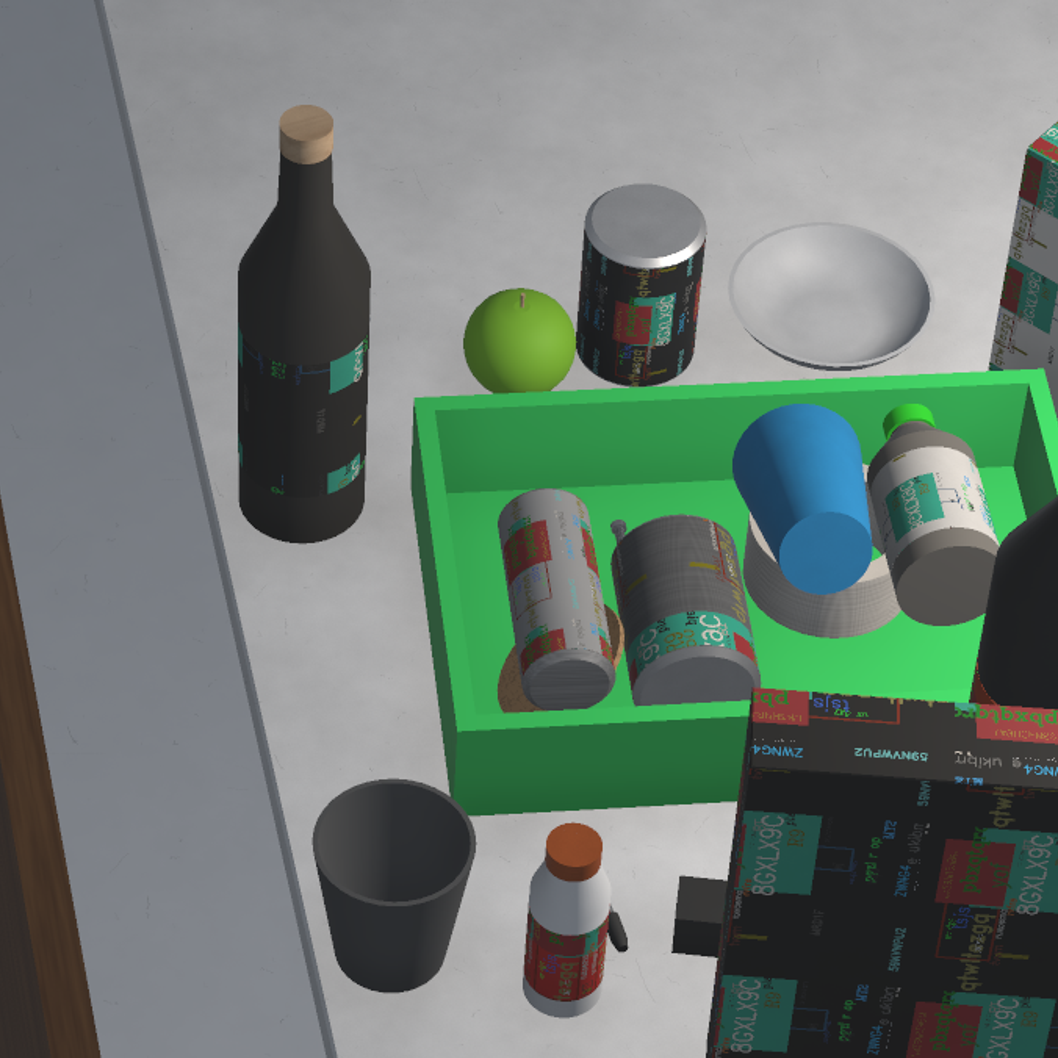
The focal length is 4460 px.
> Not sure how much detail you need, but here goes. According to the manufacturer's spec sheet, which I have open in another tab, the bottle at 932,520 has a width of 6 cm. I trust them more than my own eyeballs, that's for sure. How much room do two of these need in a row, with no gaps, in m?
0.12 m
